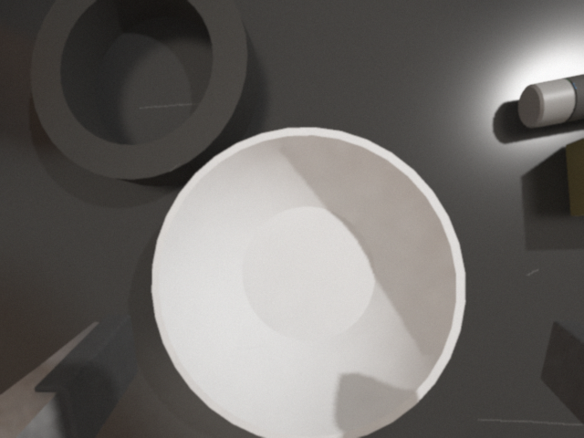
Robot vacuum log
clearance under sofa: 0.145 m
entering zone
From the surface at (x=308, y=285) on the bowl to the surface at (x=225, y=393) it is 0.058 m.
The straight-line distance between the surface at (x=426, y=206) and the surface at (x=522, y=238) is 0.061 m.
